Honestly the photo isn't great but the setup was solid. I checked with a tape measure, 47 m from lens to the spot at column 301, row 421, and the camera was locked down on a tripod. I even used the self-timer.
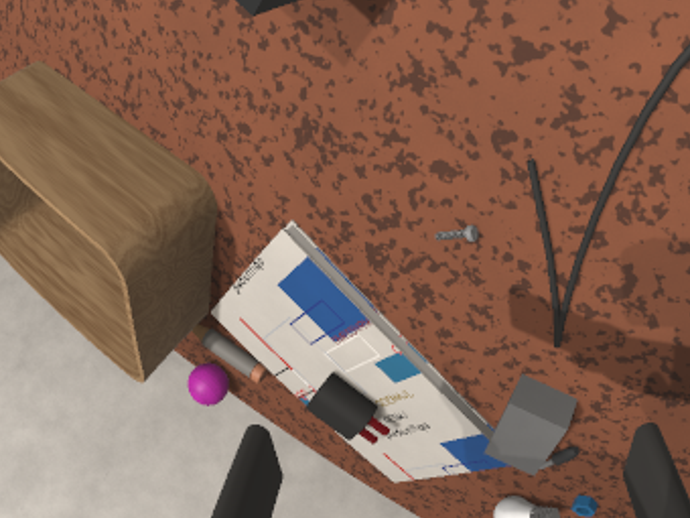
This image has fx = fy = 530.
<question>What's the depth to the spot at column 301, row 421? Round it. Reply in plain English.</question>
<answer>47 m can't be right. It looks like about 47 centimeters.</answer>
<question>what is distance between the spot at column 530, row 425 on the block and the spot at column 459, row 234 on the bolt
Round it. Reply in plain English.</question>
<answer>Just about 11 centimeters.</answer>
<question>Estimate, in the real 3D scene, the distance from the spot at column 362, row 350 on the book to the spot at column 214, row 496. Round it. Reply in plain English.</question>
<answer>Close to 57 centimeters.</answer>
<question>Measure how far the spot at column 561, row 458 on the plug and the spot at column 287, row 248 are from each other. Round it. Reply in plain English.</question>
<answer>Estimated: 21 centimeters.</answer>
